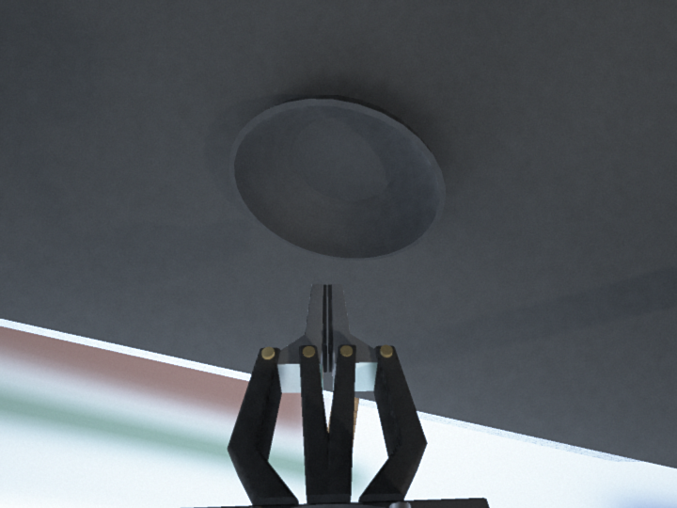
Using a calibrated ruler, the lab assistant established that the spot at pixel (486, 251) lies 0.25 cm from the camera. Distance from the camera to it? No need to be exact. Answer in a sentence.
Roughly 0.25 m. The 0.25 cm figure must have the wrong number or unit.

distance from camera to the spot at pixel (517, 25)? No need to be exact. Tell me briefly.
Close to 0.13 m.

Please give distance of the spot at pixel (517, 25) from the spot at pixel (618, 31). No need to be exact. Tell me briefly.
About 0.04 m apart.

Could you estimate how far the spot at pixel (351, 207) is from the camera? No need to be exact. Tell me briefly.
0.23 m or so.

